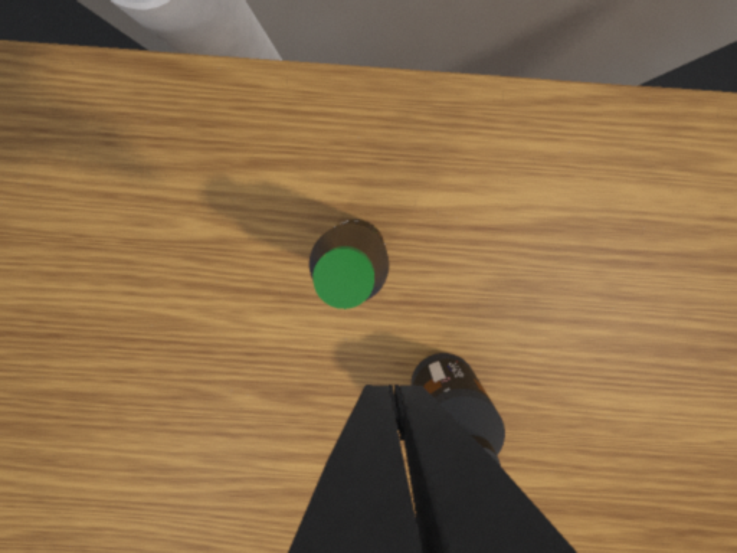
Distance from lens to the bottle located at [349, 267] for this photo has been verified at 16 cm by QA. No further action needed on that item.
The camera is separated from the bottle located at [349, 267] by 16 cm.
